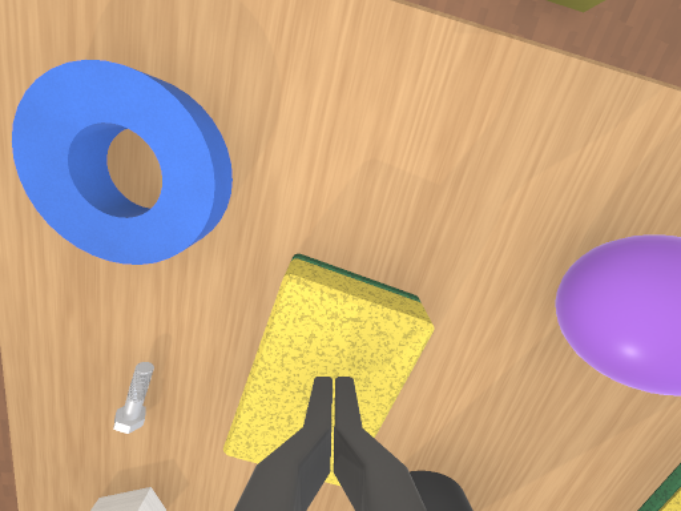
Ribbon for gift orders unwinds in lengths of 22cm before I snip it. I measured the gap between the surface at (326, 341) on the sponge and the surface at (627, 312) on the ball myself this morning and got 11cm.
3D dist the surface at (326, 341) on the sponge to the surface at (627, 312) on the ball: 11cm
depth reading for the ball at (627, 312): 11cm
